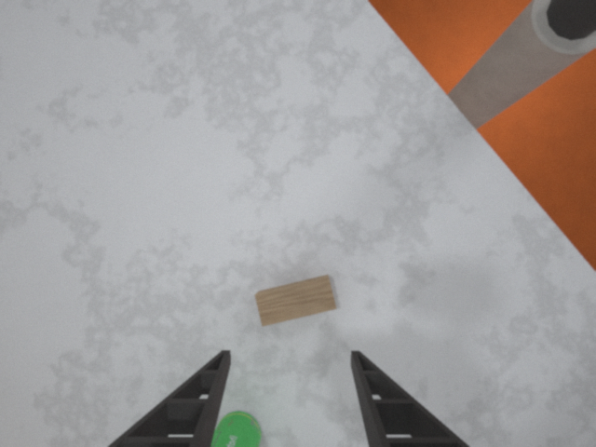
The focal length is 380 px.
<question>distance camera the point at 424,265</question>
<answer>44.3 centimetres</answer>
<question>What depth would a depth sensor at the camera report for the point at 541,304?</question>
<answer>43.5 centimetres</answer>
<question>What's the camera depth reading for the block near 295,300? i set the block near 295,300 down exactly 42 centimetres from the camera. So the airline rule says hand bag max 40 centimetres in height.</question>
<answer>42 centimetres</answer>
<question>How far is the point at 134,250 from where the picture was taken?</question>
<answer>46.3 centimetres</answer>
